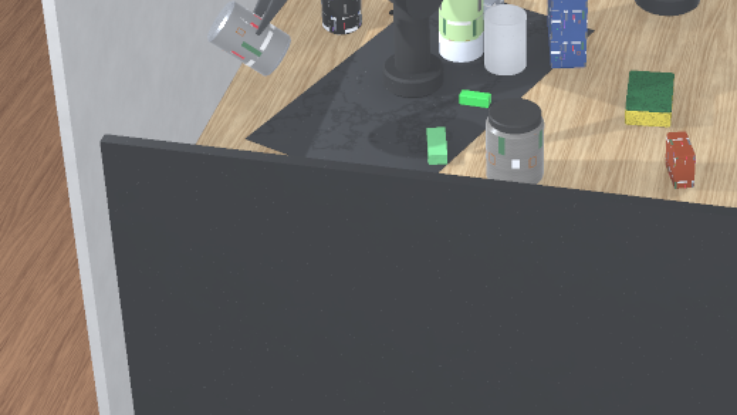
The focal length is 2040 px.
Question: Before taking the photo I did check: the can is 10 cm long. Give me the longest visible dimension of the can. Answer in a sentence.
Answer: It's 10 cm, as stated.

